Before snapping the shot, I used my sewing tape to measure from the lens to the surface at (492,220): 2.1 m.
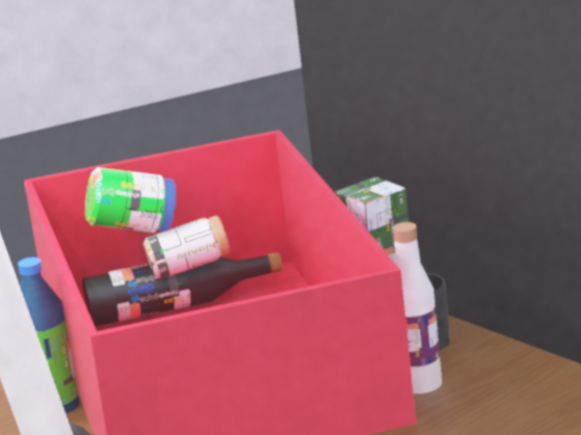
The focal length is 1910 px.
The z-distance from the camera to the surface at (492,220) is 2.1 m.
